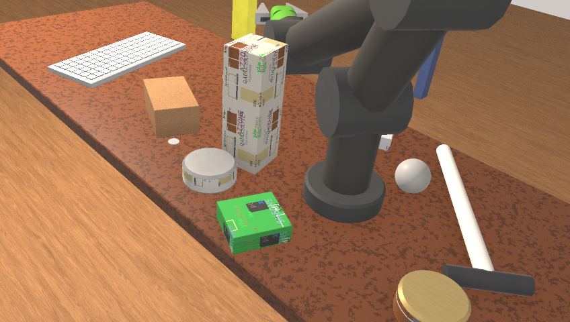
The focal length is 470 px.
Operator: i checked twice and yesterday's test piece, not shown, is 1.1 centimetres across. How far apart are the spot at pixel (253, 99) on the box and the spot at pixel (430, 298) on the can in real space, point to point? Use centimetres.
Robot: approx. 36.8 centimetres
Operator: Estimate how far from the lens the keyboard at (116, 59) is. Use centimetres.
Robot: approx. 106.3 centimetres
